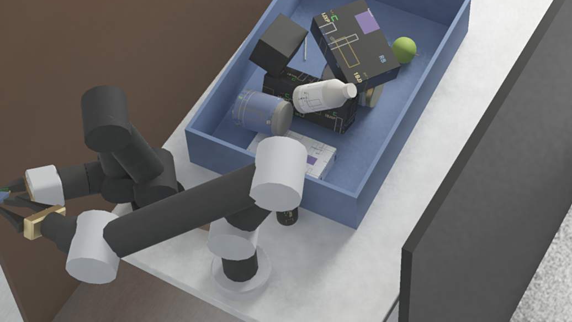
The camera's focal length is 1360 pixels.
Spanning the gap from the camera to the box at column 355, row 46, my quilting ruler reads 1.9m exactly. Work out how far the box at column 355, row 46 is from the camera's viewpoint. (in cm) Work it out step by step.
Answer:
Distance from the camera ≈ 190.0 cm (as stated)
No estimate is needed, so the answer is 190.0 cm.
